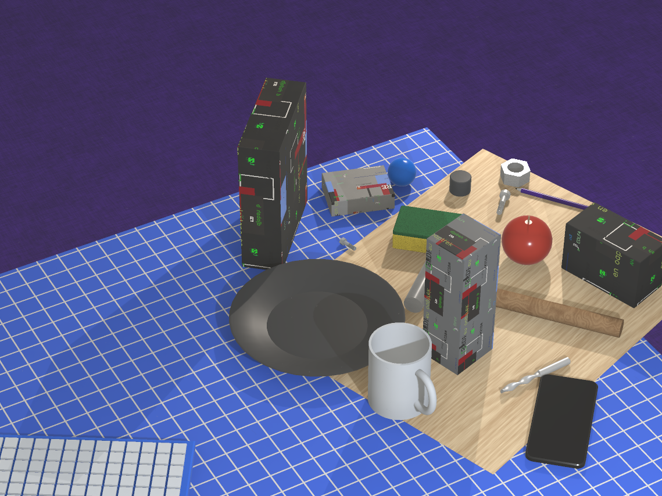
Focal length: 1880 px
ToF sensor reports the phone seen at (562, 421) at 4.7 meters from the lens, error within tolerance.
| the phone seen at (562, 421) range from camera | 4.7 meters. |
